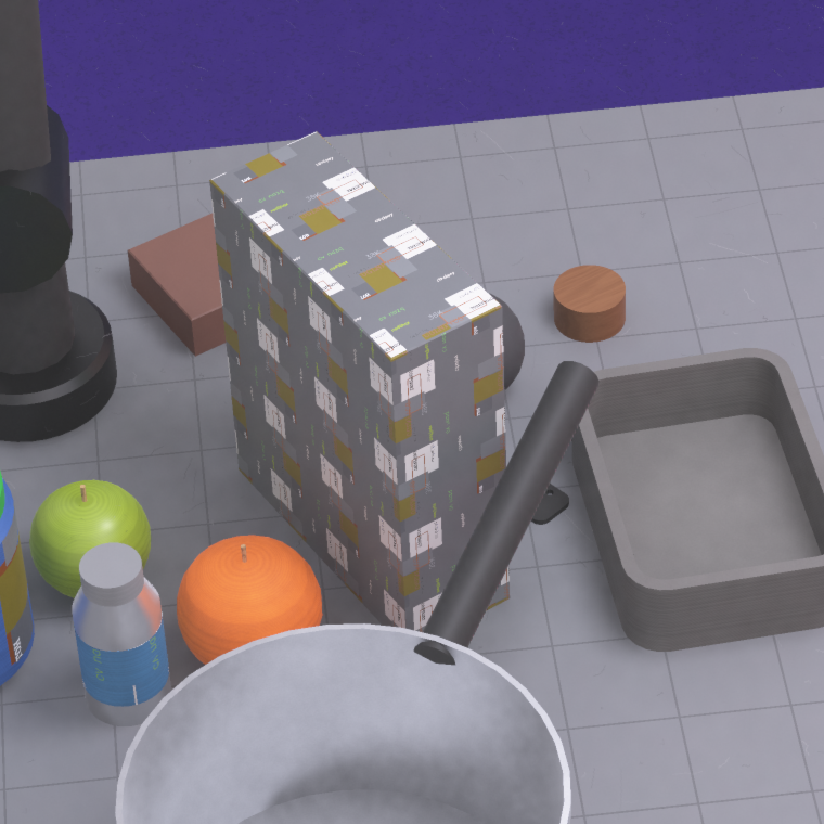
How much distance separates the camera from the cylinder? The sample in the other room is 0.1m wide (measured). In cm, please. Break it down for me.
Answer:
Physical size ≈ 3.8 cm
Edges: (554, 303), (625, 303)
Apparent size = 625 − 554 = 71 px
Focal length ≈ 3460 px
Depth = focal length × physical size ÷ apparent size = 3460 × 3.8 ÷ 71 = 185.2 cm
